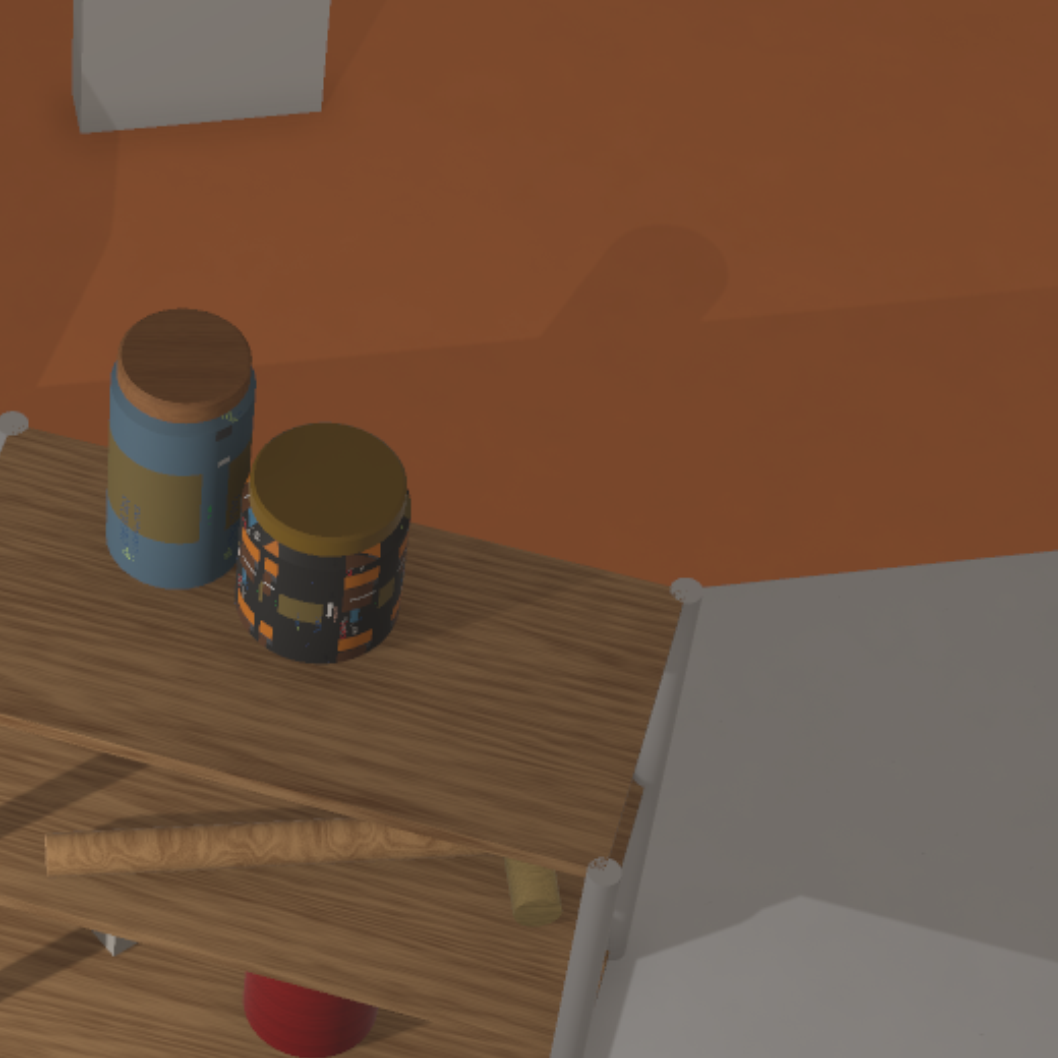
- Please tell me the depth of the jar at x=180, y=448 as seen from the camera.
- About 2.08 m
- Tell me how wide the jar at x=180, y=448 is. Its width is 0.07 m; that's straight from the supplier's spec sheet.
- 0.07 m
